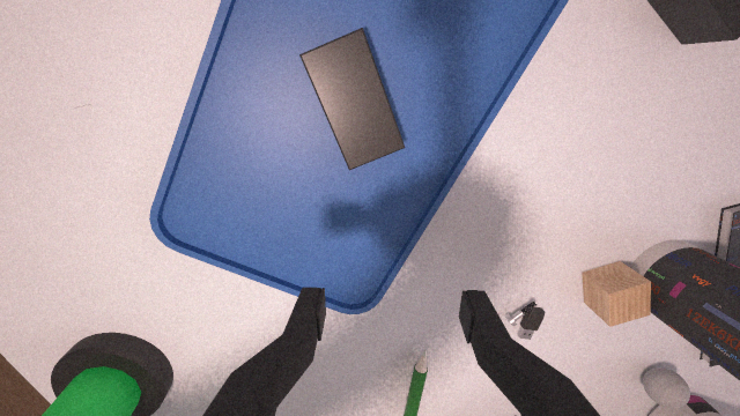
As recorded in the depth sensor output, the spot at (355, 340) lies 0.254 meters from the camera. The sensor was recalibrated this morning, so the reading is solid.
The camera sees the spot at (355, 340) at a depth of 0.254 meters.
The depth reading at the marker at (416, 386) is 0.262 meters.
